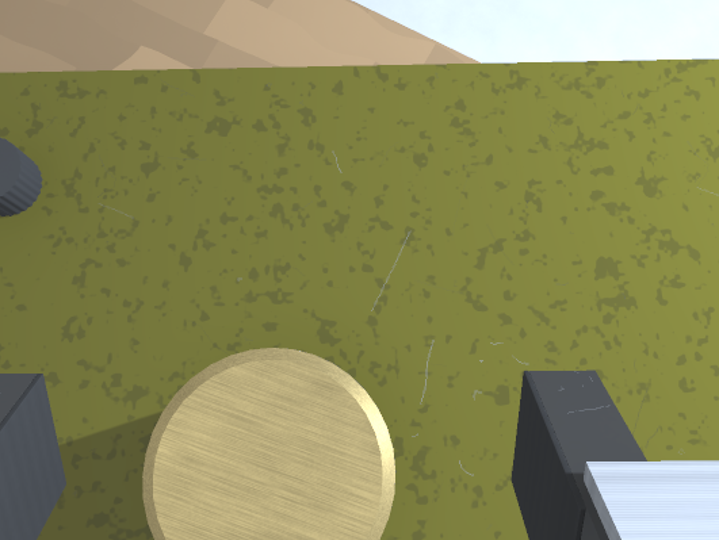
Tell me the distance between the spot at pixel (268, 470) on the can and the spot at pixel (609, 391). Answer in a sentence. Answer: As the crow flies, the spot at pixel (268, 470) on the can to the spot at pixel (609, 391) is 7.2 in.
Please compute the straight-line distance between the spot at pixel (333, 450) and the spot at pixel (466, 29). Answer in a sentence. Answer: Measured point to point, the spot at pixel (333, 450) and the spot at pixel (466, 29) are 37.9 in apart.
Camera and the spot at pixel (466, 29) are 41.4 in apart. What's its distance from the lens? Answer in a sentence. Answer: Relative to the camera, the spot at pixel (466, 29) sits at a depth of 41.4 in.
